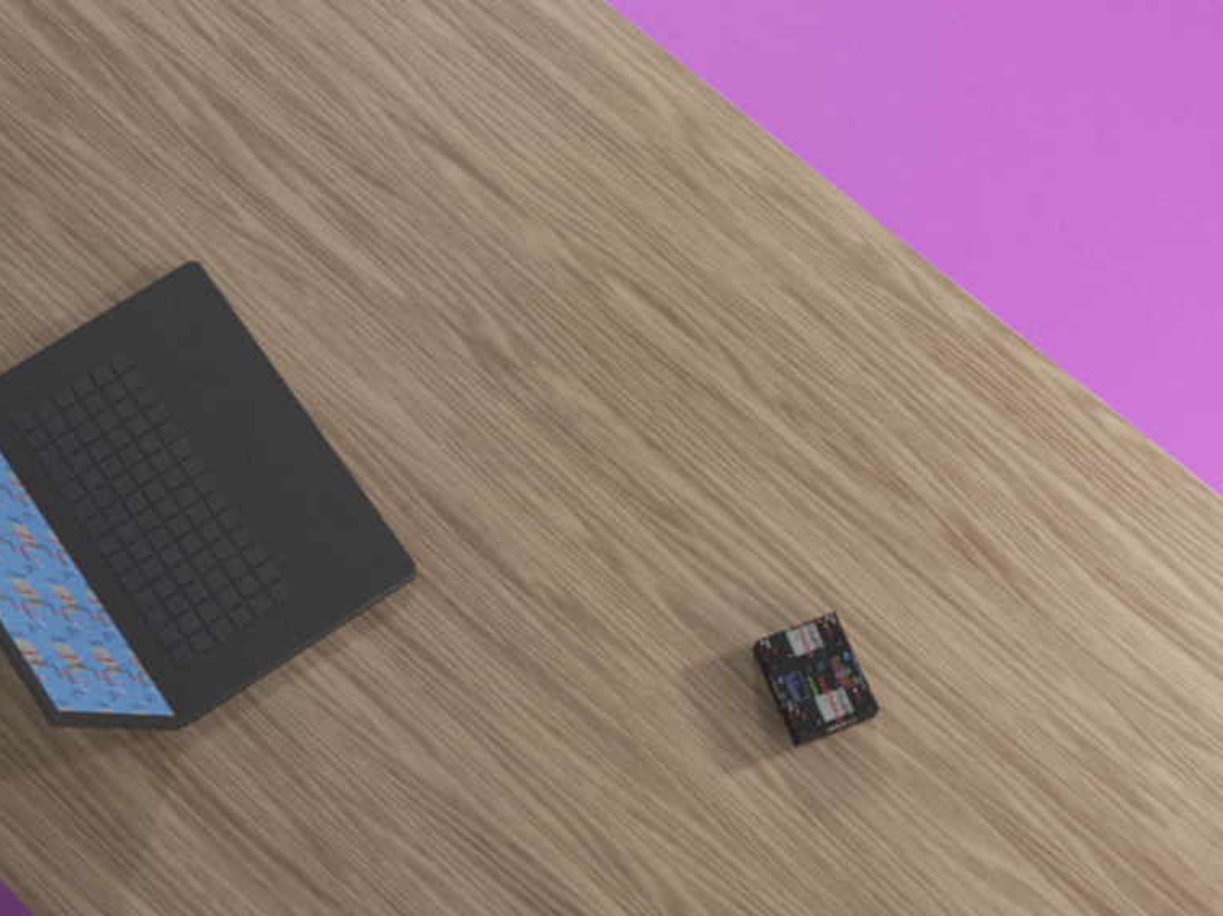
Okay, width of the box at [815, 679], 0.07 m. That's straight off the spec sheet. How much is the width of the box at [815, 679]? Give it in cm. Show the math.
Physical span ~ 7.0 cm (from the question)
No estimate is needed, so the answer is 7.0 cm.
